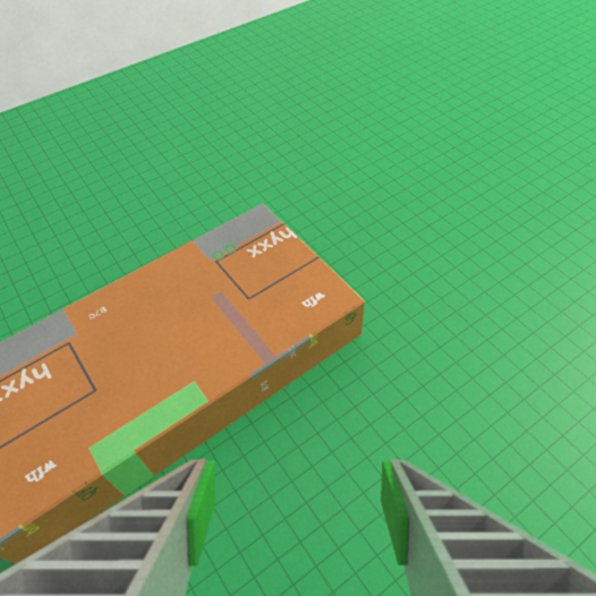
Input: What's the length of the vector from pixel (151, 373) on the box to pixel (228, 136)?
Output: Around 6.4 in.
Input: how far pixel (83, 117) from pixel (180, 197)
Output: Around 3.9 in.
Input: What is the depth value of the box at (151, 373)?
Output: Around 6.9 in.
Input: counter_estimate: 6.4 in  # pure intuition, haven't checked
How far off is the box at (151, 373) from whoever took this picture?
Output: Around 6.9 in.
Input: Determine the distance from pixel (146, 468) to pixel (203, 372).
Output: Around 1.4 in.
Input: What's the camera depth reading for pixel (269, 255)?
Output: Around 8.1 in.
